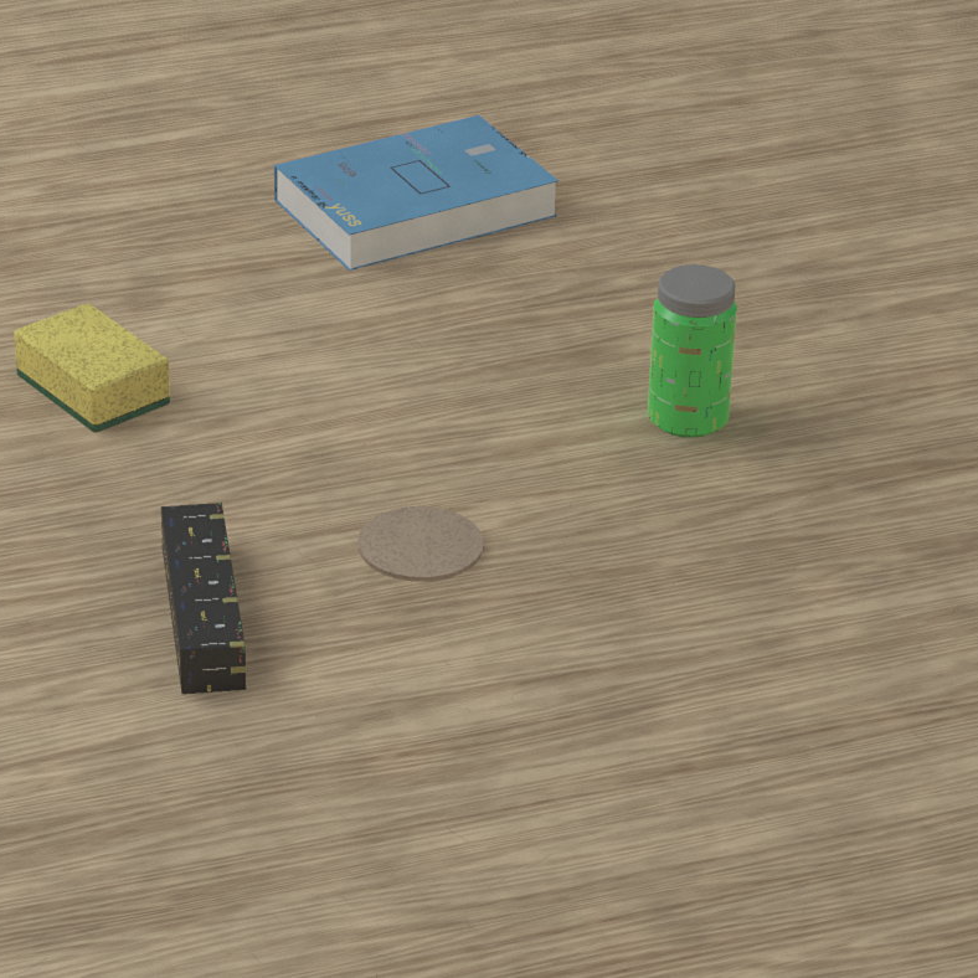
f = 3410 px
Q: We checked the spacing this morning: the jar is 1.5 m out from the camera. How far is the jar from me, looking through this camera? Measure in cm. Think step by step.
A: Depth ≈ 150.0 cm (from the question)
There's nothing to calculate: the depth is 150.0 cm.
